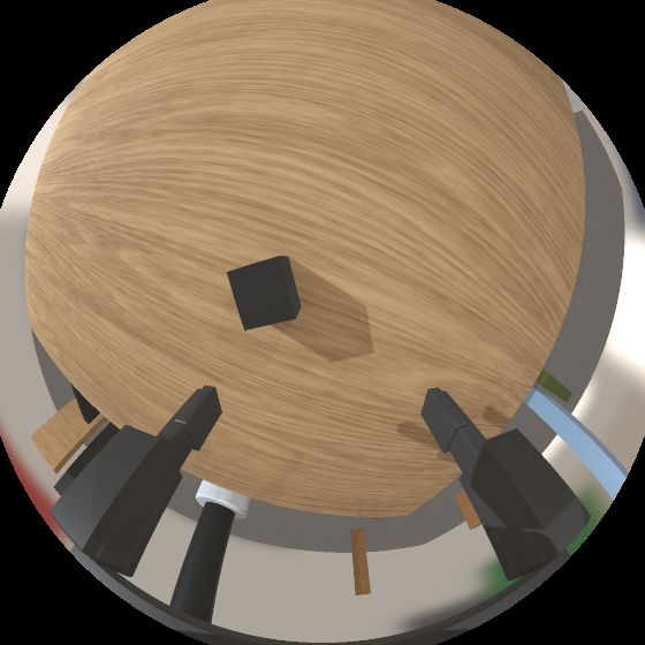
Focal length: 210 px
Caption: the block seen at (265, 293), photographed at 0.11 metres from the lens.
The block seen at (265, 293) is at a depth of 0.11 metres.
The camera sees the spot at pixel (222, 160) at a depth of 0.11 metres.
